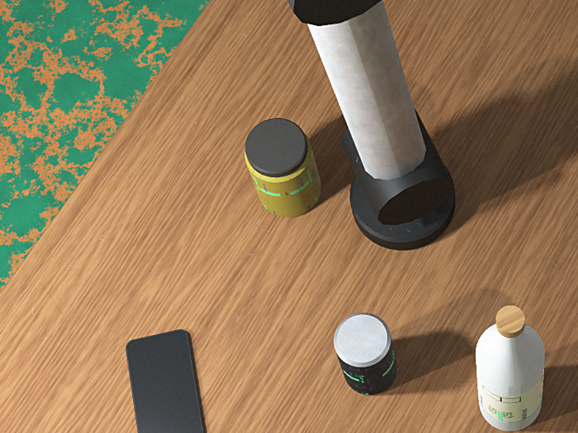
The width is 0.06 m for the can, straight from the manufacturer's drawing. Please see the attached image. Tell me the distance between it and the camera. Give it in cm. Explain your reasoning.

Physical span ≈ 6.0 cm, as given
Edge pixels: (339, 362), (392, 345)
Span in the image = √((392 − 339)² + (362 − 345)²) = 56 px
Focal length ≈ 1530 px
Depth = focal length × physical span / span in the image = 1530 × 6.0 / 56 = 163.9 cm
